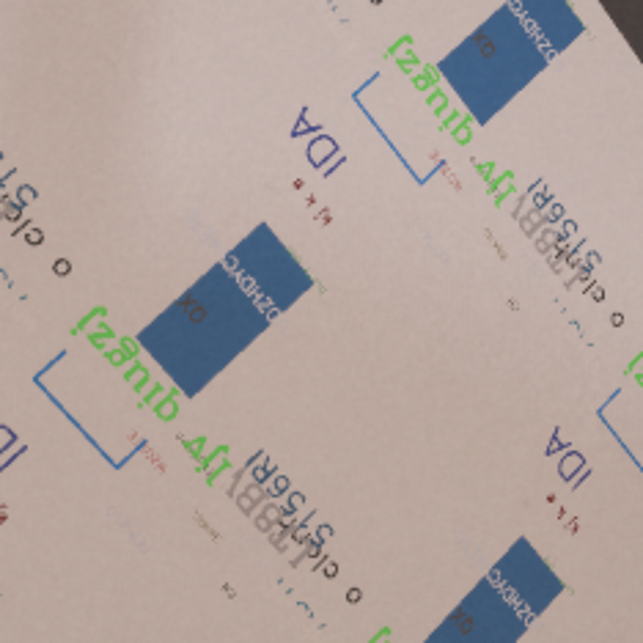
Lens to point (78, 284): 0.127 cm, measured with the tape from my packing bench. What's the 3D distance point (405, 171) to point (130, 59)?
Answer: Around 0.037 metres.
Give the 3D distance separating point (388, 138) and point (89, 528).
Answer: About 0.062 metres apart.
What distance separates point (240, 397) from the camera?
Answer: I'd say 0.133 metres.
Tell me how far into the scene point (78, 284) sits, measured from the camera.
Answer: It looks closer to 0.127 metres, so I'd double-check that 0.127 cm.
